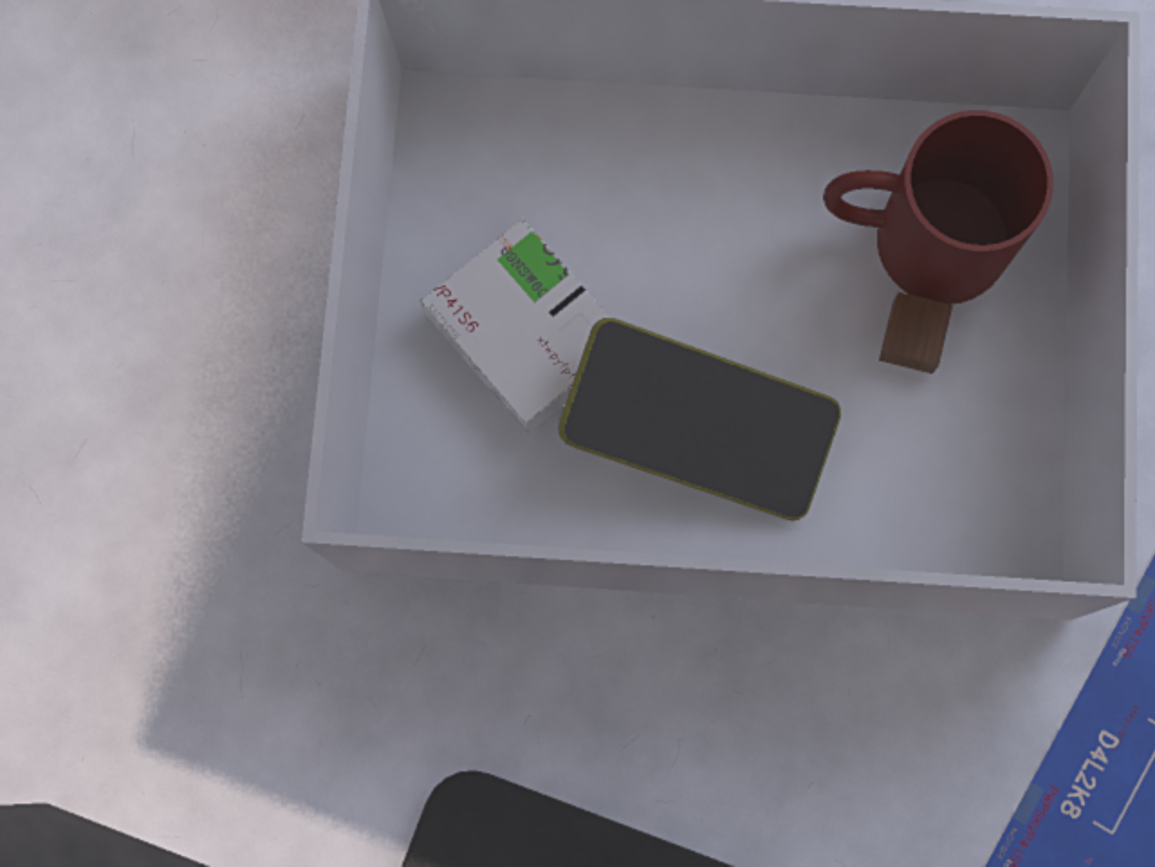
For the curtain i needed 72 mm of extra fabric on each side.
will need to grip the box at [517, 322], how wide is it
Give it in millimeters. 76
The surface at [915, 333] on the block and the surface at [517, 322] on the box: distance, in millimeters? 220
